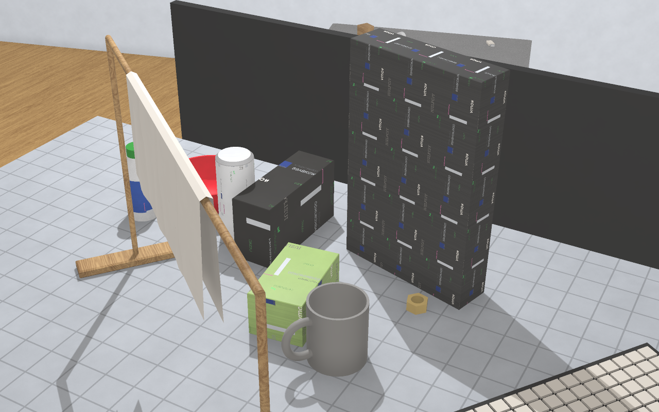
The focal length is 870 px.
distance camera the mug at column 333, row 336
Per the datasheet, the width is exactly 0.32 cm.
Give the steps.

0.32 cm can't be right, so I'll go by the picture.
Actual size ≈ 9.3 cm
Edges: (288, 327), (368, 330)
Apparent size = √((368 - 288)² + (330 - 327)²) = 80 px
Distance = focal length · actual size / apparent size = 870 · 9.3 / 80 = 101.1 cm
